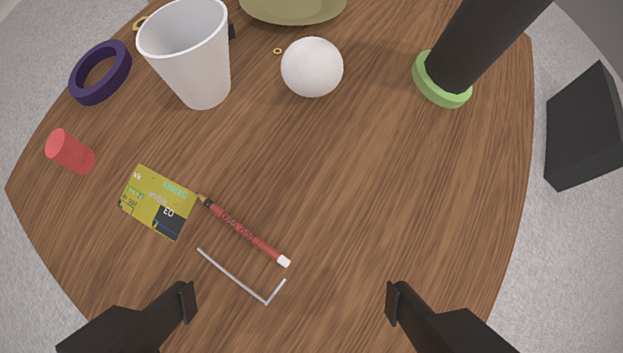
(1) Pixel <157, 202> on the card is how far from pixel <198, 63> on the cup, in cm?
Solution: 14.4
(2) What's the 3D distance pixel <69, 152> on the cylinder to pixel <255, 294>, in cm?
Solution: 25
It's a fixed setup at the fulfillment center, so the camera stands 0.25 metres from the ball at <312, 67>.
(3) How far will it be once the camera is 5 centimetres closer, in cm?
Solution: 20
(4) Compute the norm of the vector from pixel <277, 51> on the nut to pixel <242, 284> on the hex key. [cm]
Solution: 28.9
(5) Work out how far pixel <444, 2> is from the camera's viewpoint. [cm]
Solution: 42.5
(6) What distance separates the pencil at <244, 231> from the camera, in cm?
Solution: 24.8
